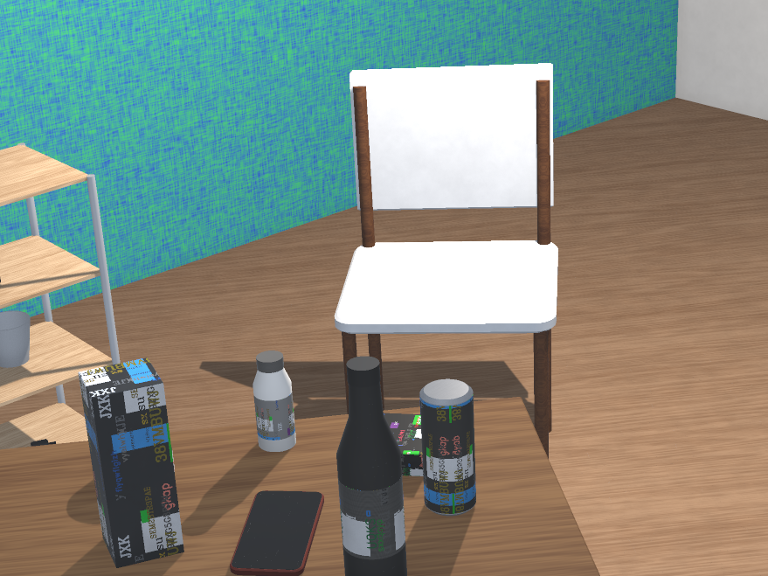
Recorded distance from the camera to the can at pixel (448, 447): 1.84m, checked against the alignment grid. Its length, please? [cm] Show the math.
Depth ≈ 184.0 cm, as given
Edges: (445, 379), (450, 514)
Span in pixels = sqrt((450 - 445)^2 + (514 - 379)^2) = 135 px
Focal length ≈ 1650 px
Real span = depth * span in pixels / focal length = 184.0 * 135 / 1650 = 15.1 cm
